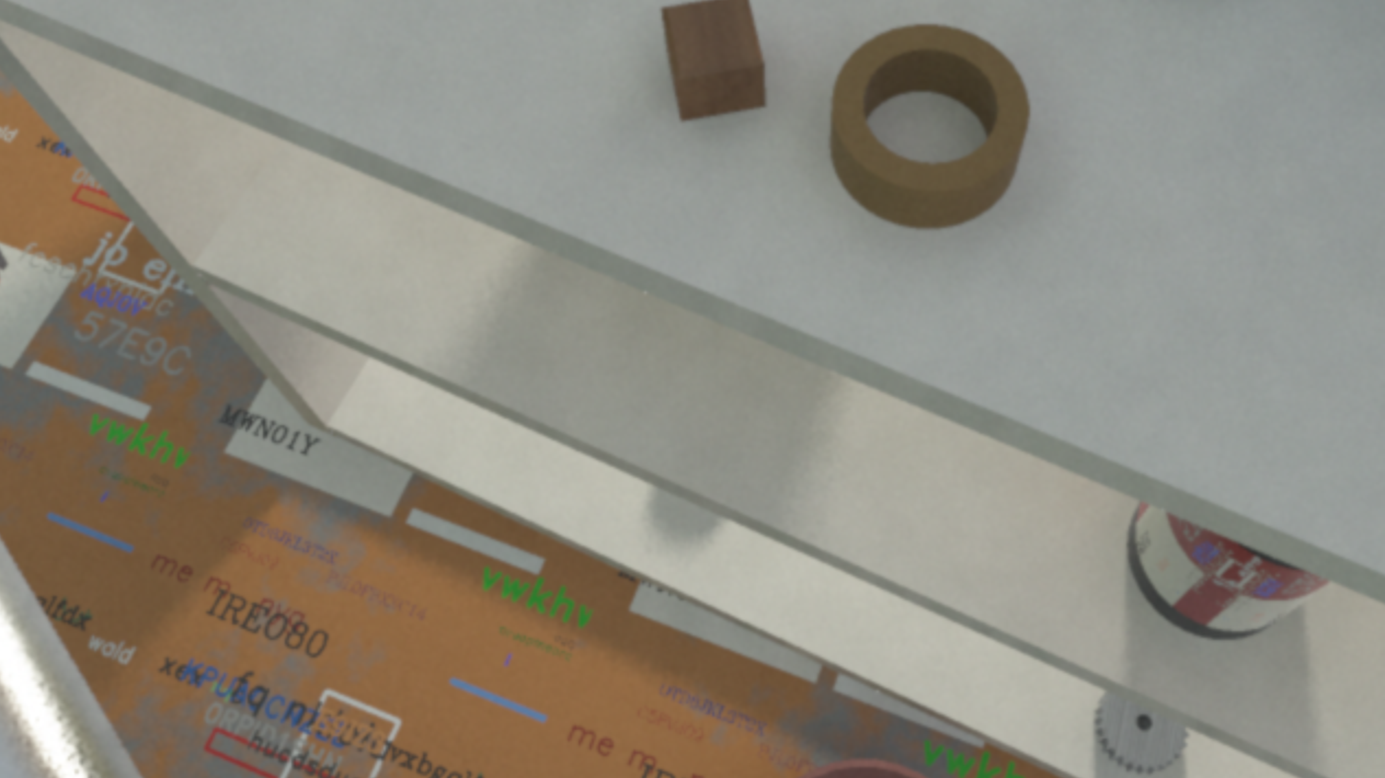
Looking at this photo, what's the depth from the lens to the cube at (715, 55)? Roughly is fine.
The cube at (715, 55) sits about 34 centimetres away.
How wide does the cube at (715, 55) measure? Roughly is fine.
2 centimetres
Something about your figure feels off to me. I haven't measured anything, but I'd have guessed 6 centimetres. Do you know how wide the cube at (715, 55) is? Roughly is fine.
2 centimetres, roughly.
